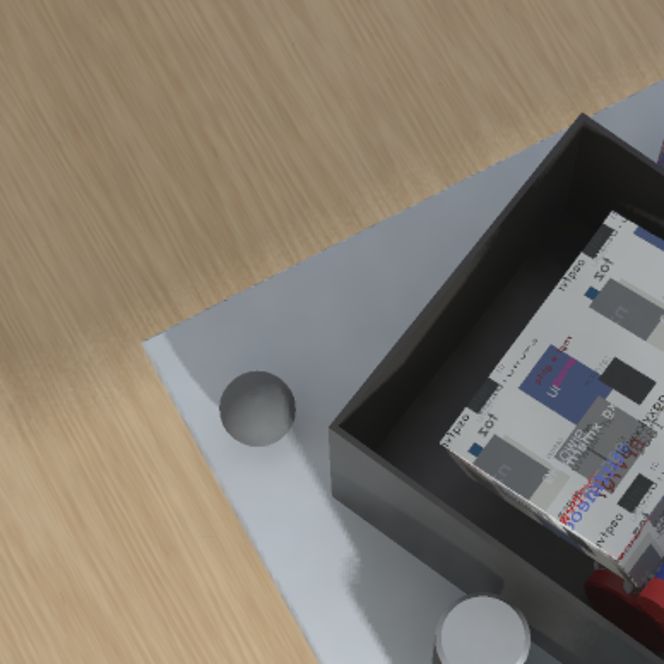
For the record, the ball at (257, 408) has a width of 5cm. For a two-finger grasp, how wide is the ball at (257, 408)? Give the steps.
Real size ≈ 5.0 cm (your figure)
There's nothing to calculate: the width is 5.0 cm.
